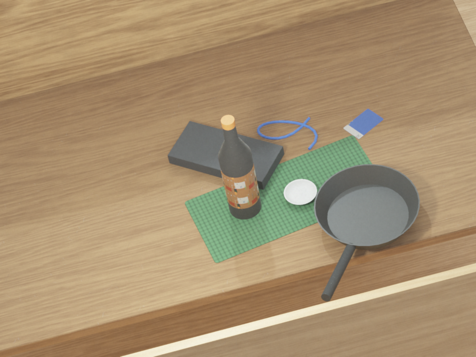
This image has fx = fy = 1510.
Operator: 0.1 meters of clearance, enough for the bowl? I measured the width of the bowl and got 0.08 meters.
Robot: yes
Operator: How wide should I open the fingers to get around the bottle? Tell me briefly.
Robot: 0.08 meters
